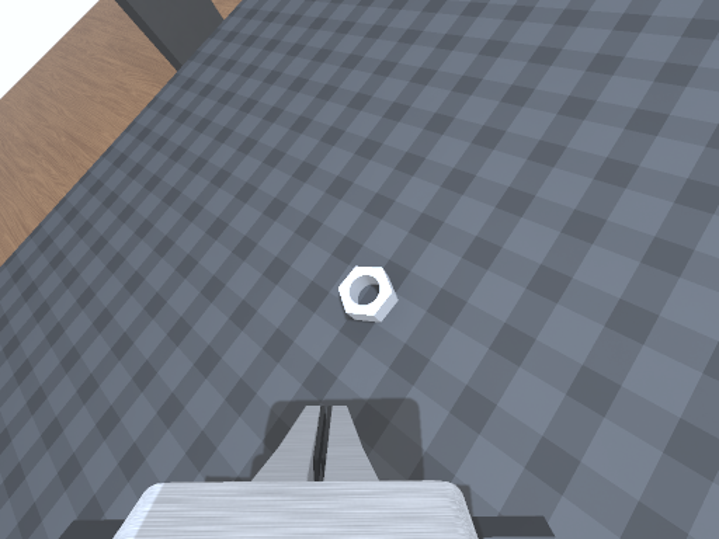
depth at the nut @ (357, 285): 18.5 centimetres.
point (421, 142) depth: 21.8 centimetres.
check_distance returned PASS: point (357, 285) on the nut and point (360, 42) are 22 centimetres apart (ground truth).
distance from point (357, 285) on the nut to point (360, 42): 22 centimetres.
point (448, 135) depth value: 21.7 centimetres.
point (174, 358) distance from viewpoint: 21.9 centimetres.
